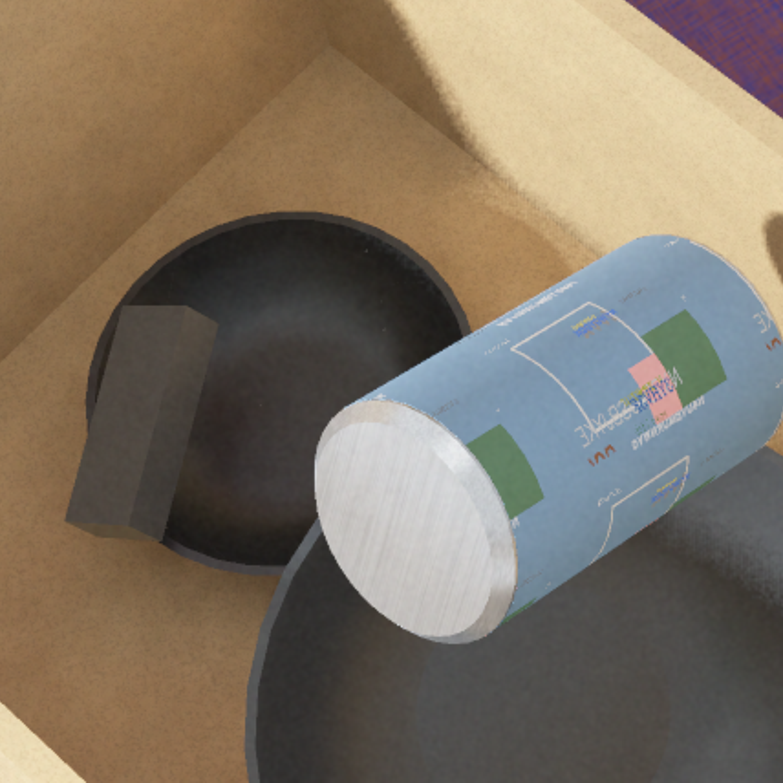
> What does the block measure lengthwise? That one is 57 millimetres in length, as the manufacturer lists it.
57 millimetres
